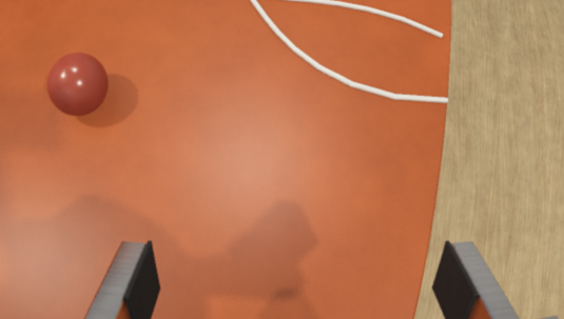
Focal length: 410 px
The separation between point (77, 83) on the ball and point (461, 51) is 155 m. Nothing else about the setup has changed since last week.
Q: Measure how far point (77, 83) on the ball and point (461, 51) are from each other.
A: Roughly 155 cm. The 155 m figure must have the wrong number or unit.
